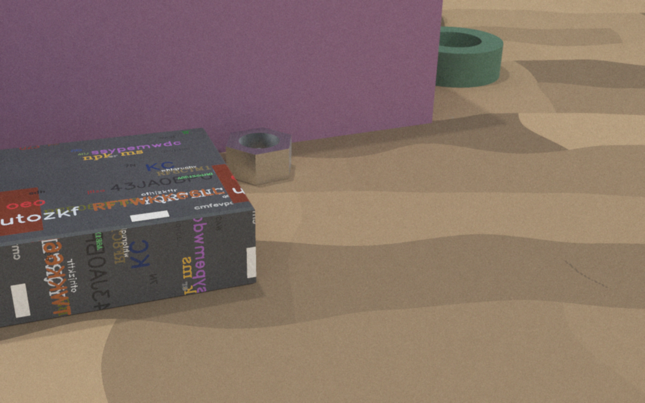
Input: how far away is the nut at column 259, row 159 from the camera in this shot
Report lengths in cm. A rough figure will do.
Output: Around 32cm
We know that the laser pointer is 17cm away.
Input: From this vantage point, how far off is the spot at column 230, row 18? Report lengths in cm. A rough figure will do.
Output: Around 33cm
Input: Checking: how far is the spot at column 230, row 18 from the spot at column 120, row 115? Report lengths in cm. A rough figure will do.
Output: Around 6cm
